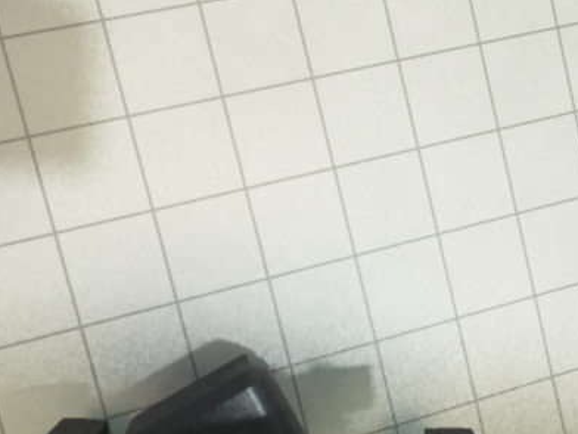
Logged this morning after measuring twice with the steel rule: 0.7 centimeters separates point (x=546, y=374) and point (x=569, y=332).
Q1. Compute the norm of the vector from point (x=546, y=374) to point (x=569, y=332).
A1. 0.7 centimeters

